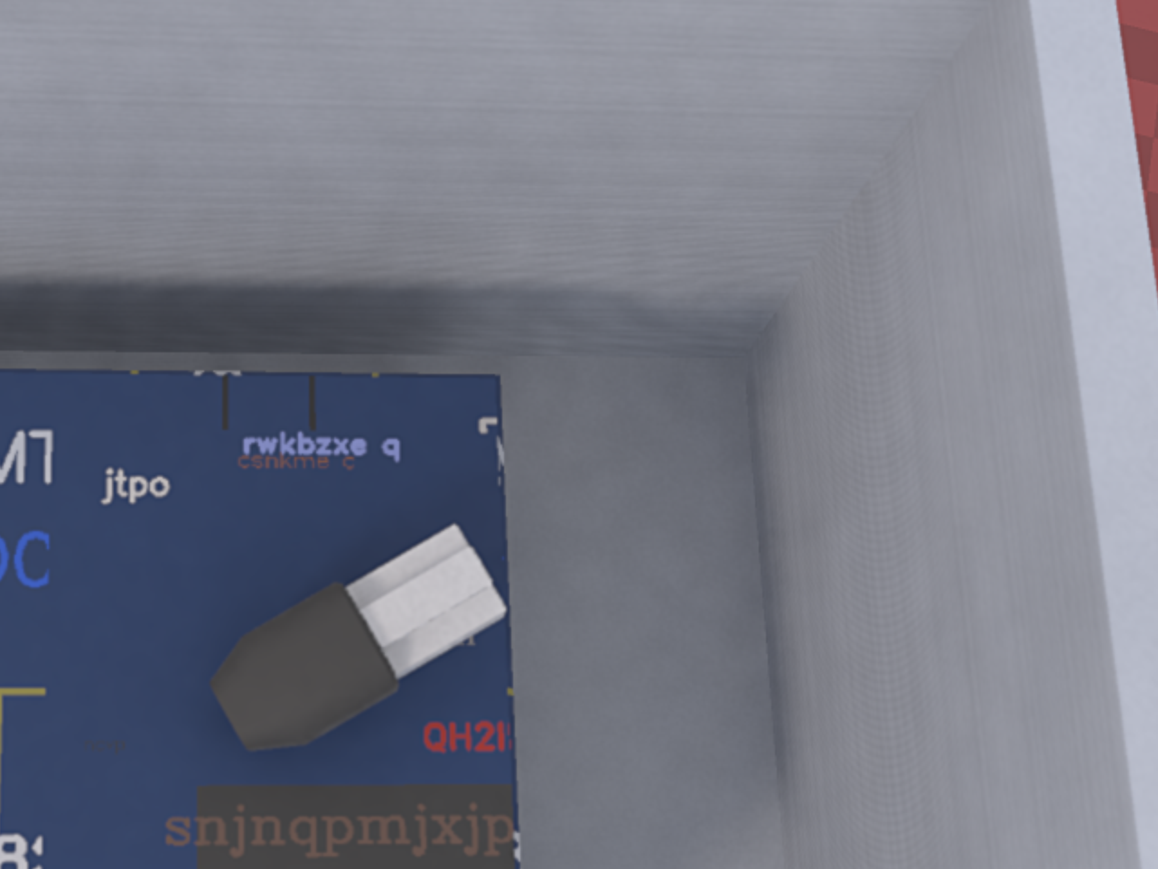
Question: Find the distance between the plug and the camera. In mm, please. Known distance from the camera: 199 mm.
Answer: 199 mm

